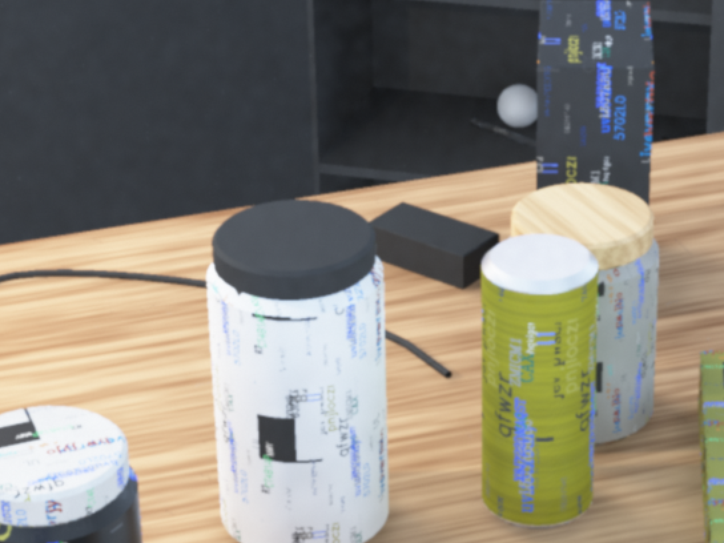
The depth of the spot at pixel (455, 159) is 224.3 cm.
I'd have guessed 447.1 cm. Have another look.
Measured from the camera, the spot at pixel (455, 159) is 224.3 cm away.
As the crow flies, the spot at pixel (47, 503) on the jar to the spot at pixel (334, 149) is 133.3 cm.
